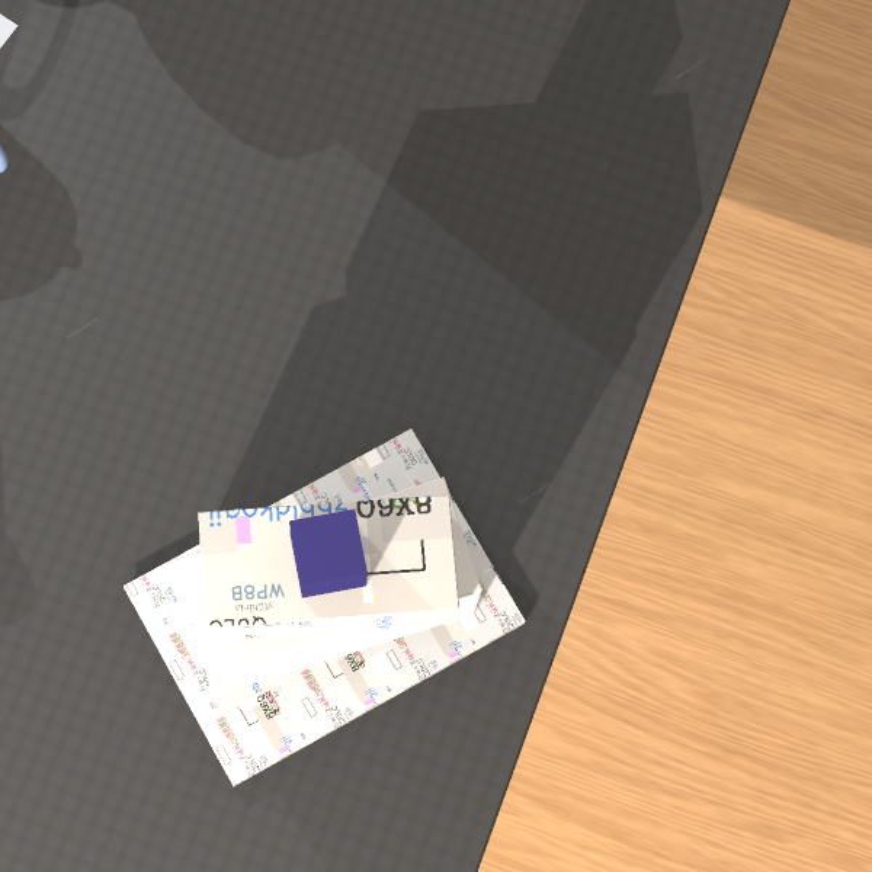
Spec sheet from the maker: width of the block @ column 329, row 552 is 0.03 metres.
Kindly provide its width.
0.03 metres
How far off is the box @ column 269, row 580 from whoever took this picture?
1.15 metres from the camera.
